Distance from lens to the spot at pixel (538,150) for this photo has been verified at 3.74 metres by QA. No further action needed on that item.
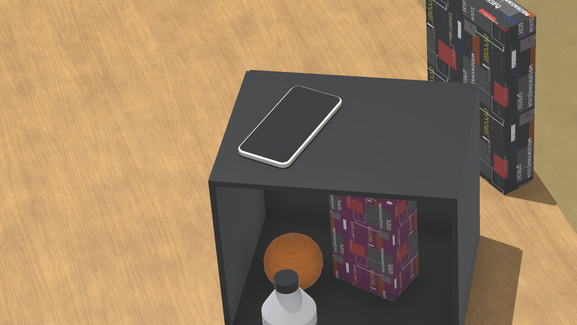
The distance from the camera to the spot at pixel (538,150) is 3.74 metres.
